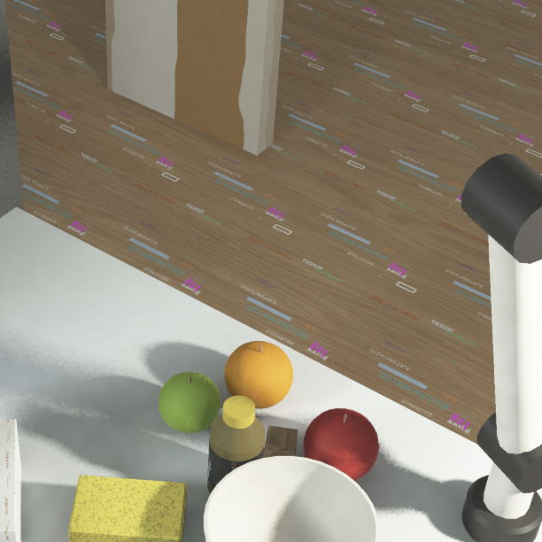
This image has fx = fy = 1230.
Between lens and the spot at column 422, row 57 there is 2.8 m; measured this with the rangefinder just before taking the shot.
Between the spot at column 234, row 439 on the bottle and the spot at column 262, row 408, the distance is 0.133 m.
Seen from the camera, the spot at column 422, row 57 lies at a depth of 2.8 m.
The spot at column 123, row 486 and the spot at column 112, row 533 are 0.047 m apart.
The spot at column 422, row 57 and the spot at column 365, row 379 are 1.046 m apart.
